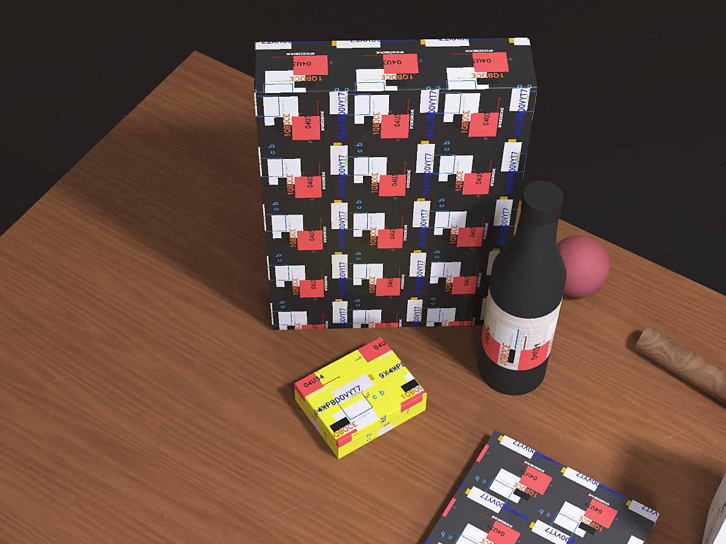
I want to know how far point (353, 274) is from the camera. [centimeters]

110.7 centimetres

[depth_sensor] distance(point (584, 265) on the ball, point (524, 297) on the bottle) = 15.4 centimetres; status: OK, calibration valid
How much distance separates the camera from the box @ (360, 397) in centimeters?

109.3 centimetres

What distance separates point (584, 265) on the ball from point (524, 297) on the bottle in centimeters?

15.4 centimetres

